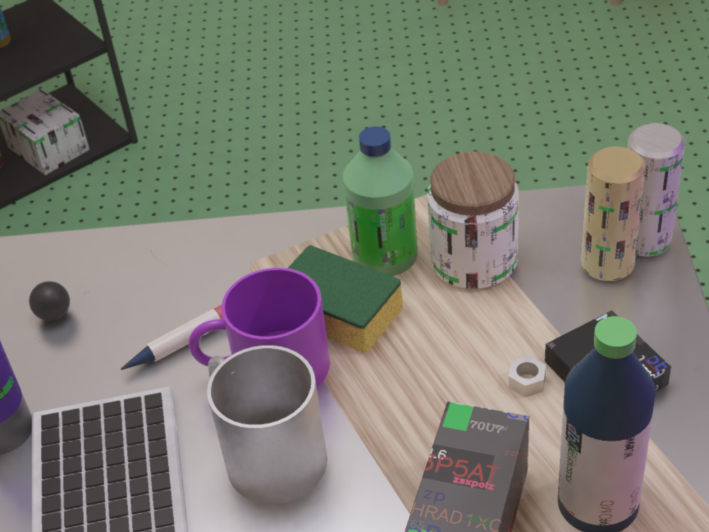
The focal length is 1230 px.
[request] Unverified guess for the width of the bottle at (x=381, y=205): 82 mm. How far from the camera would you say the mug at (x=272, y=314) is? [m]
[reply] 1.19 m.
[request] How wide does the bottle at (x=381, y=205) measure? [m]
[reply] 0.066 m.
